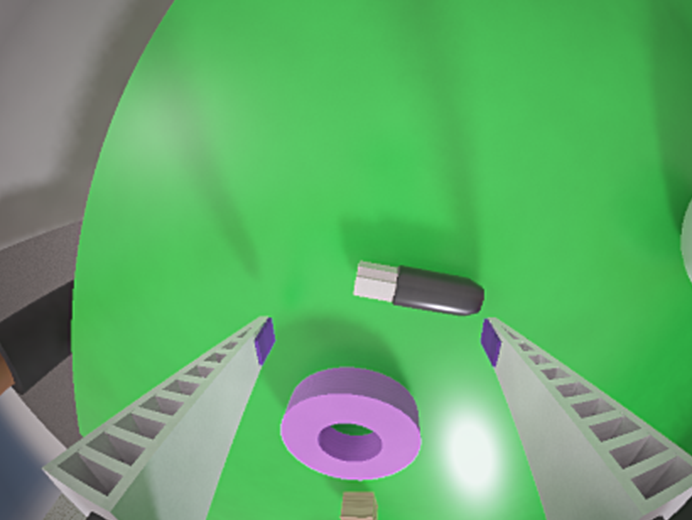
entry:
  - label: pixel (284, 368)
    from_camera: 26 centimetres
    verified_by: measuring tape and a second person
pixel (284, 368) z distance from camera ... 26 centimetres
